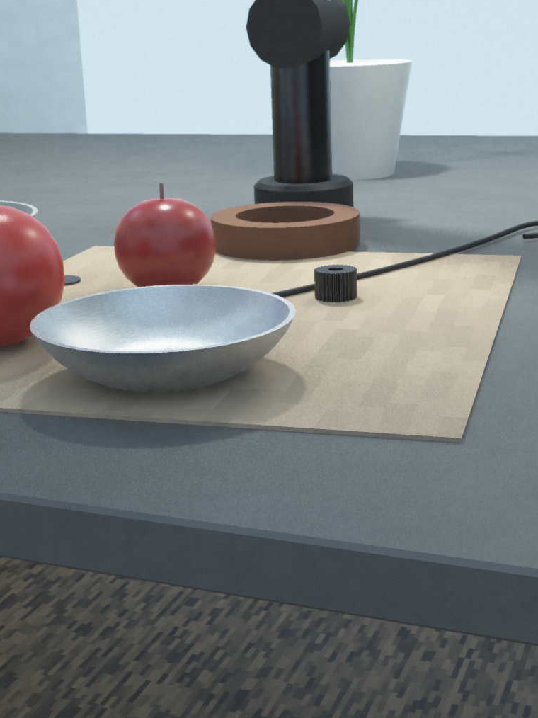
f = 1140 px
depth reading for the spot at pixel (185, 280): 71.8 cm
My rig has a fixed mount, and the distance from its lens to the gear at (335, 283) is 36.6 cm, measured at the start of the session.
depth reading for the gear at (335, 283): 36.6 cm
